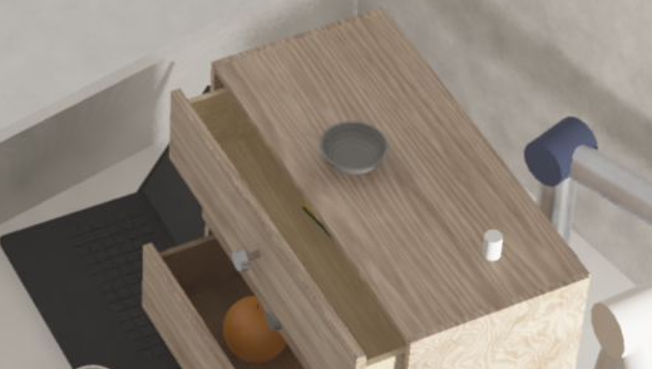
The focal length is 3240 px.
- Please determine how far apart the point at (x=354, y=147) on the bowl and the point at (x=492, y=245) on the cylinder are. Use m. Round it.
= 0.2
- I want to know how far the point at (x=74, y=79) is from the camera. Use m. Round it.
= 6
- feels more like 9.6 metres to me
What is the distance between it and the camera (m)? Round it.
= 6
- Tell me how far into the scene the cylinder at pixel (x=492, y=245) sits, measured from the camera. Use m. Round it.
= 3.6
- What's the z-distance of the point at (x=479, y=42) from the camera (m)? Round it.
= 4.5
